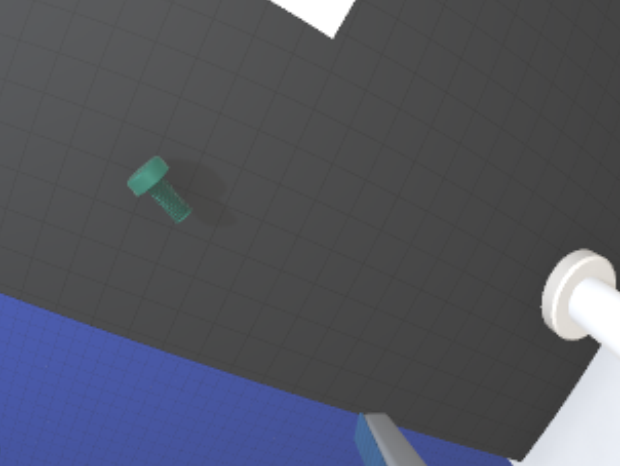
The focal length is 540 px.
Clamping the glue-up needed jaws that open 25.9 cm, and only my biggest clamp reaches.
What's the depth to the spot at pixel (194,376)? 117.8 cm
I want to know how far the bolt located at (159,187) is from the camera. 36.3 cm
